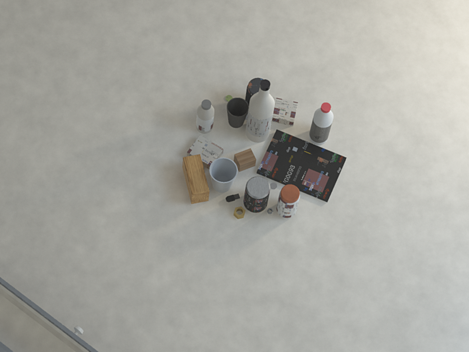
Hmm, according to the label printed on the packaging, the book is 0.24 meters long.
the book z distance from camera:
3.99 meters.
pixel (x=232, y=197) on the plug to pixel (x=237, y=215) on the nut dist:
0.06 meters.
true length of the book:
0.24 meters.
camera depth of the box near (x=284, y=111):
4.05 meters.
